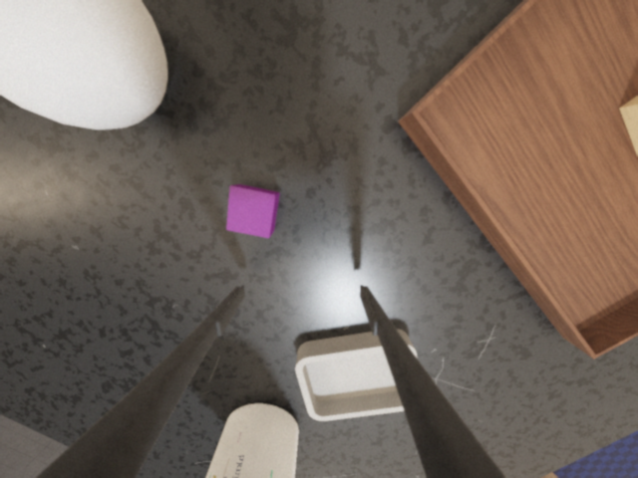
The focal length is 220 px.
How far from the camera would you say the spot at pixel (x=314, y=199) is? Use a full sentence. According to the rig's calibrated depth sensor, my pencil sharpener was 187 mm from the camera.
The camera is separated from the spot at pixel (x=314, y=199) by 140 mm.
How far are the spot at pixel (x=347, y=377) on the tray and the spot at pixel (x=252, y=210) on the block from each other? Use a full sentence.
The direct distance between the spot at pixel (x=347, y=377) on the tray and the spot at pixel (x=252, y=210) on the block works out to 157 mm.
